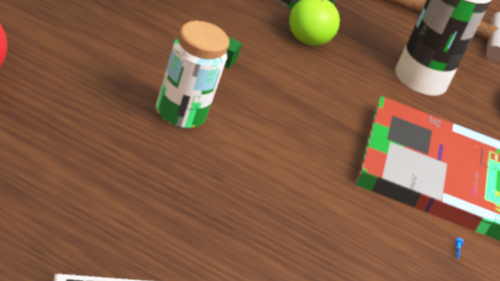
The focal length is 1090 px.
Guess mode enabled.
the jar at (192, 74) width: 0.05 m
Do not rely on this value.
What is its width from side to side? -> 0.06 m.
